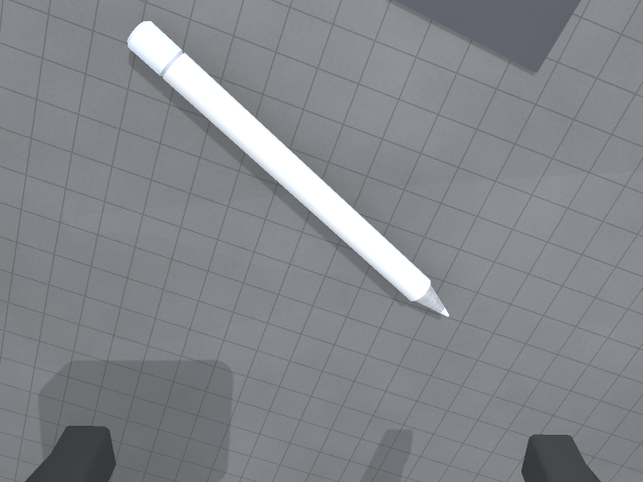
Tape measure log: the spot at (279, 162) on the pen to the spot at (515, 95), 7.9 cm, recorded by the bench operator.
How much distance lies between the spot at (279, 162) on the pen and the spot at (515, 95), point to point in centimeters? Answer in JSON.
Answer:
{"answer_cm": 7.9}
